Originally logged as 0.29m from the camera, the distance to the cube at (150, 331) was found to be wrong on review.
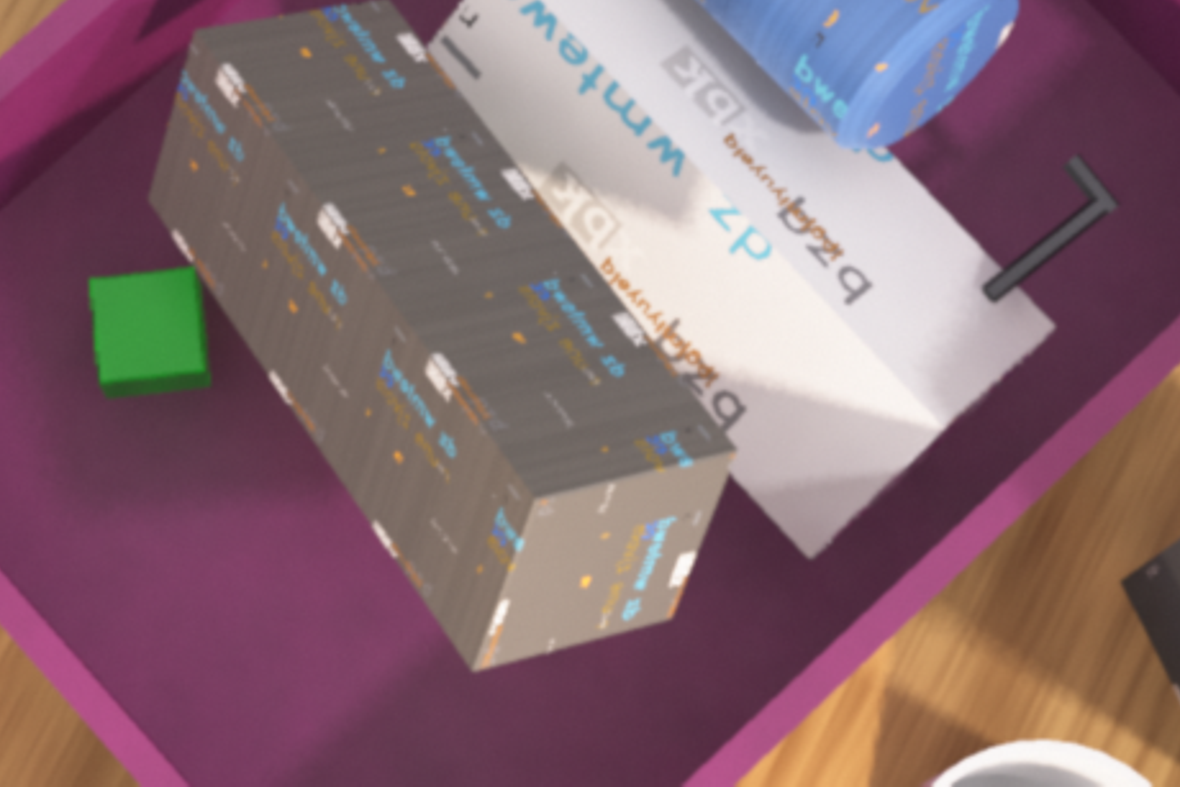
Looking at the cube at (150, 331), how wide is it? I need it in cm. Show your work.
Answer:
Distance from the camera ≈ 132.3 cm
Endpoints: (96, 338), (204, 327)
Size in pixels = √((204 − 96)² + (338 − 327)²) = 109 px
Focal length ≈ 4270 px
True size = distance from the camera × size in pixels ÷ focal length = 132.3 × 109 ÷ 4270 = 3.4 cm
